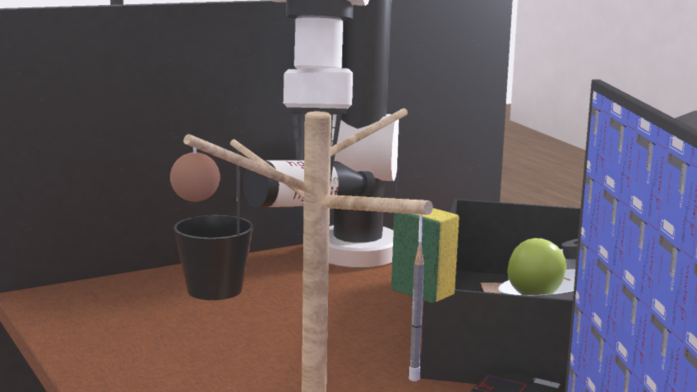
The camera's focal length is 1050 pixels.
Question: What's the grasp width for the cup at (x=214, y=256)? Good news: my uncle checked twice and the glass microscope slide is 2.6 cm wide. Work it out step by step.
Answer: Depth ≈ 115.0 cm
Edge pixels: (180, 258), (247, 258)
Apparent size = 247 - 180 = 67 px
Physical size = depth * apparent size / focal length = 115.0 * 67 / 1050 = 7.3 cm
